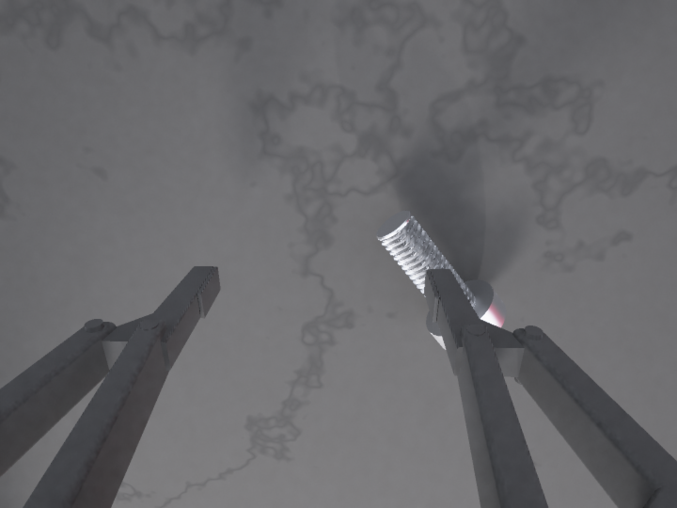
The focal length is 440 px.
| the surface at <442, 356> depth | 20.6 cm |
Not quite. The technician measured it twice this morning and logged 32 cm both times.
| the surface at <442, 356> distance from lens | 32 cm |
